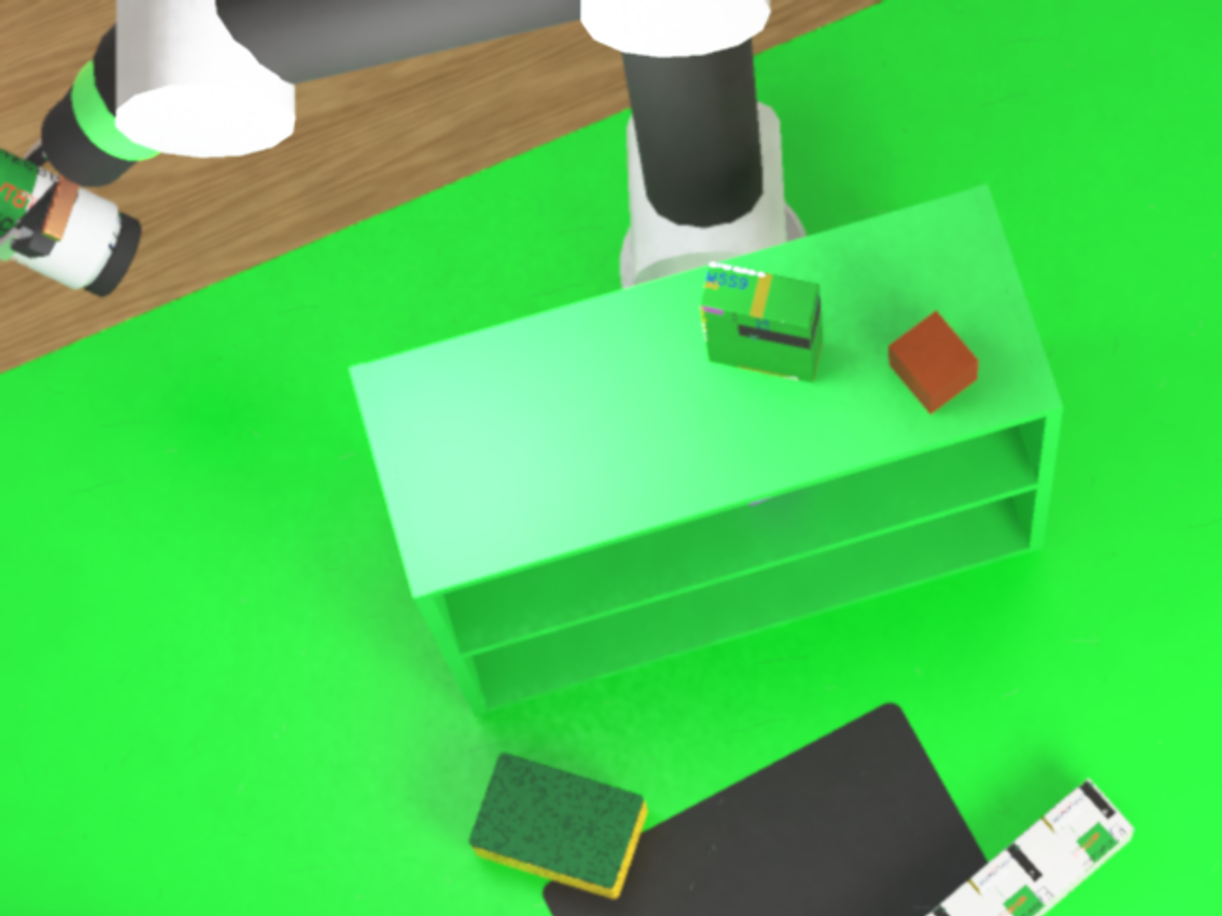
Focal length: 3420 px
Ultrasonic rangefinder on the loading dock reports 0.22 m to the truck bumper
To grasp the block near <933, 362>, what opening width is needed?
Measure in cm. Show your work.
Distance ≈ 204.0 cm
Edge pixels: (905, 384), (960, 340)
Size in pixels = √((960 − 905)² + (384 − 340)²) = 70 px
True size = distance × size in pixels ÷ focal length = 204.0 × 70 ÷ 3420 = 4.2 cm
